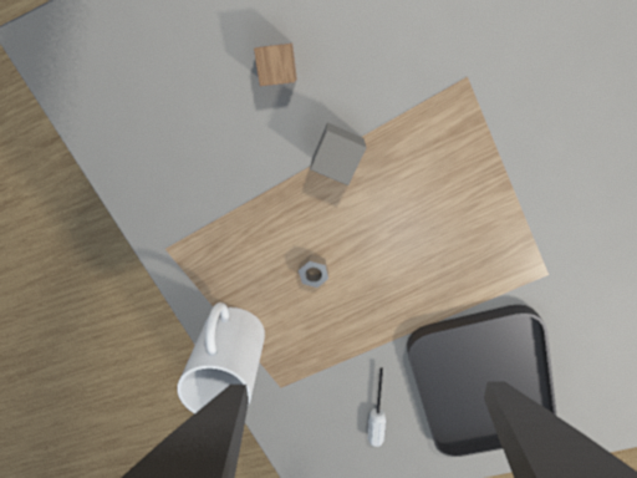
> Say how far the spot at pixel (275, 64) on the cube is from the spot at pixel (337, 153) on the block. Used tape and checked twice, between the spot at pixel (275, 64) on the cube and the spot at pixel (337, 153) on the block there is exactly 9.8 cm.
9.8 cm
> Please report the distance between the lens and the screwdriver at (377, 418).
58.6 cm
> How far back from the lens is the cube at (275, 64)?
37.6 cm
